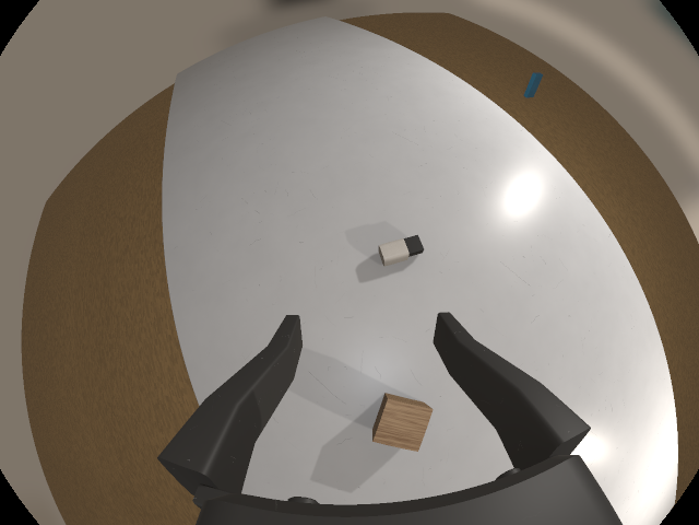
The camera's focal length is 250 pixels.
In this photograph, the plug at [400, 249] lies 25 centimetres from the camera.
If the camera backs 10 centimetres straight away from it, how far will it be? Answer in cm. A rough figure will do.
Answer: 35 centimetres.
